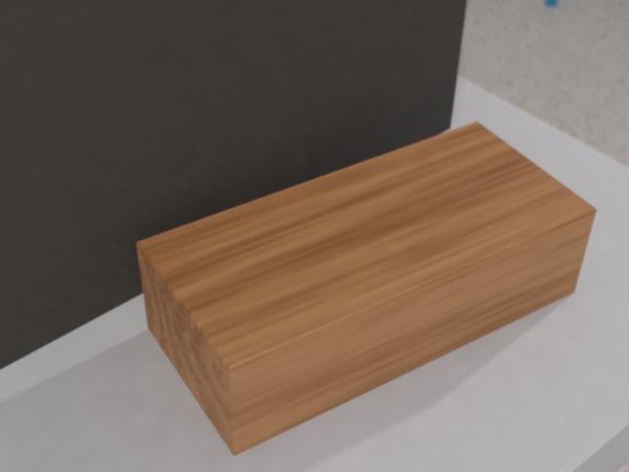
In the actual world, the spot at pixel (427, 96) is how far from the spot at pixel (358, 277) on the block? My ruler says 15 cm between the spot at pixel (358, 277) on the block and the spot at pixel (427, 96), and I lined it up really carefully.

I get 15 cm.

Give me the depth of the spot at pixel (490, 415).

The camera is 32 cm from the spot at pixel (490, 415).

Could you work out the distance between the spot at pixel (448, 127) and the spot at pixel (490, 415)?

Straight line: 17.9 cm.

